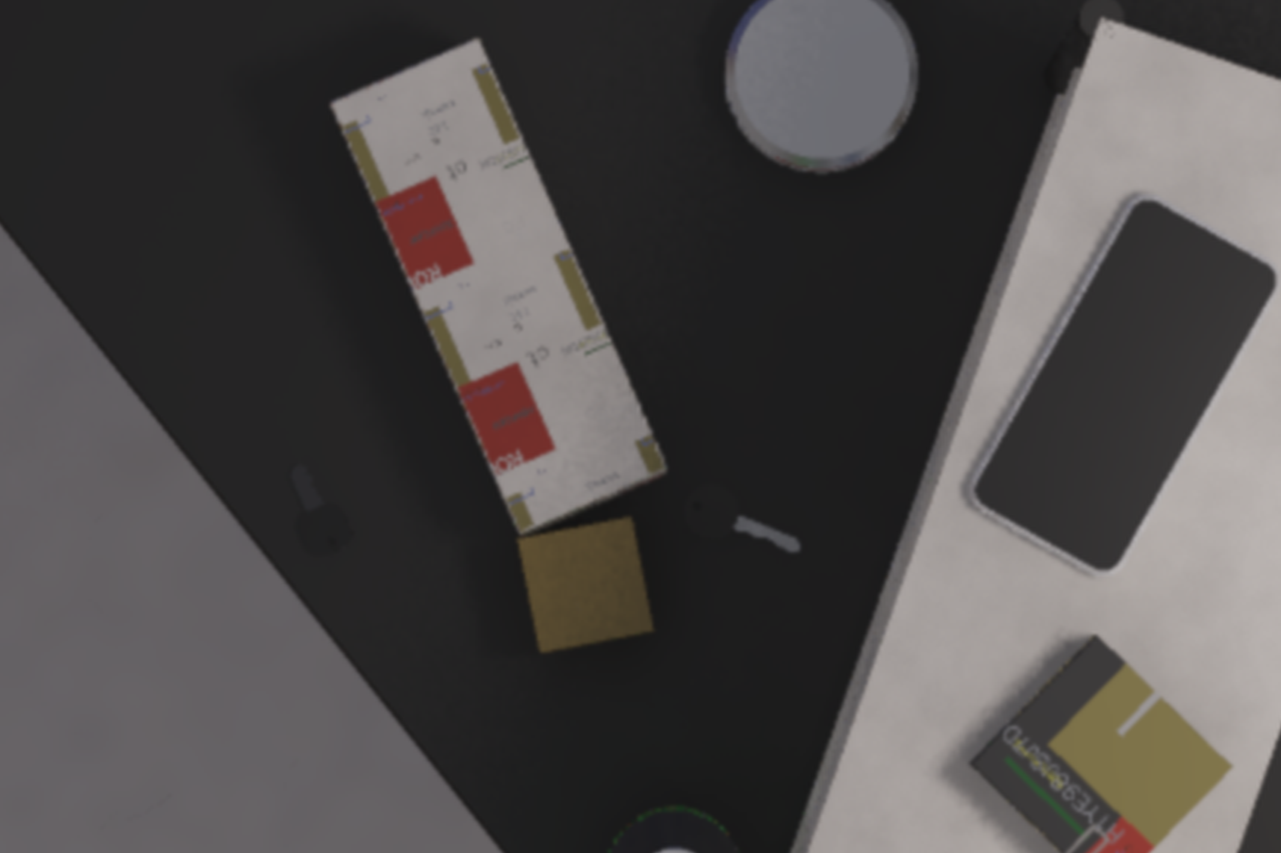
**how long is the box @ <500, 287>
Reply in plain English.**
Around 0.2 meters long.

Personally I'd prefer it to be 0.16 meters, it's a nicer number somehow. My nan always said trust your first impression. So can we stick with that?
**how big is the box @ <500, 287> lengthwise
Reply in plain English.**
It's about 0.2 meters long.

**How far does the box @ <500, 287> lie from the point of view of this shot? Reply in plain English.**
The box @ <500, 287> sits about 3.57 meters away.

